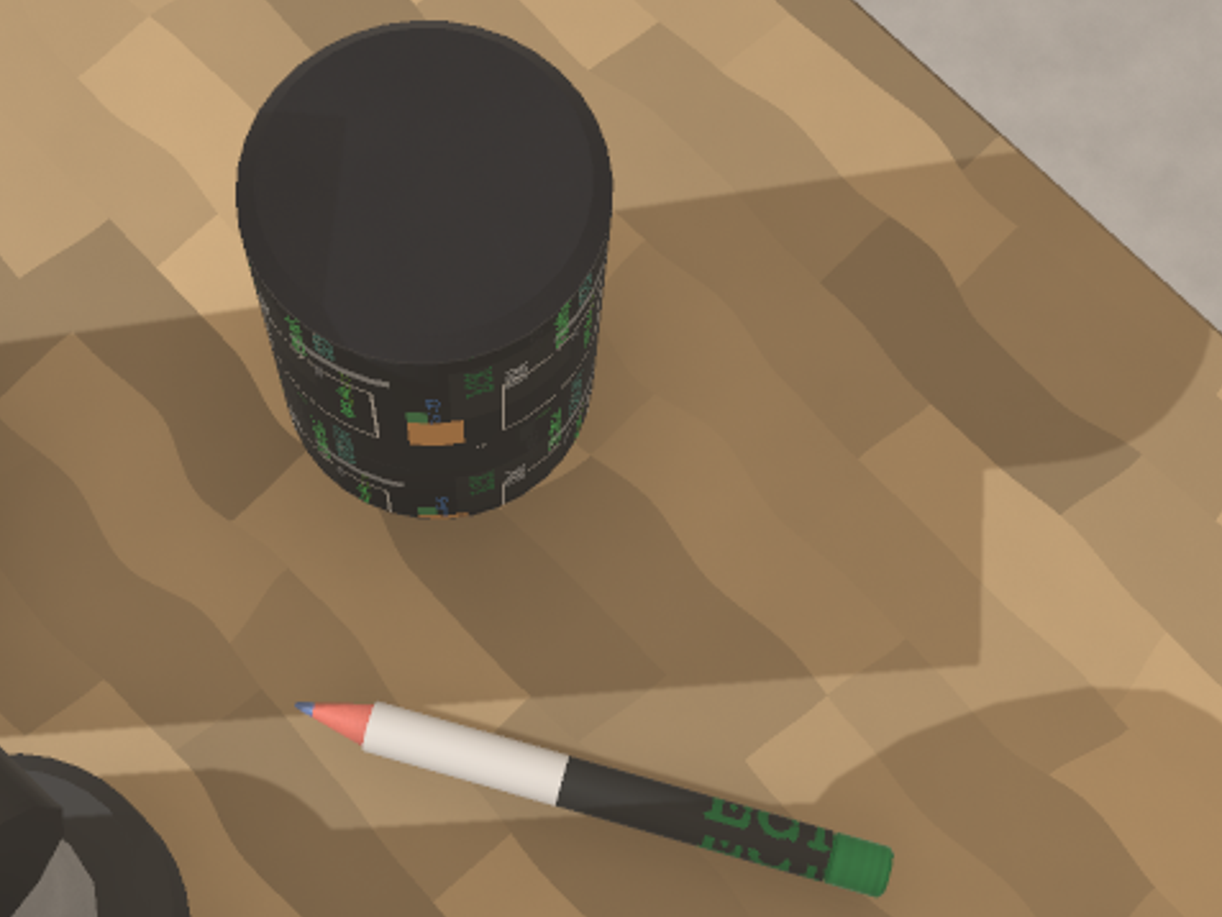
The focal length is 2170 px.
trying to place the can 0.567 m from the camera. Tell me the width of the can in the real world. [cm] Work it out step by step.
Depth ≈ 42.0 cm
Endpoints: (252, 270), (603, 270)
Apparent size = 603 - 252 = 351 px
Real size = depth × apparent size / focal length = 42.0 × 351 / 2170 = 6.8 cm
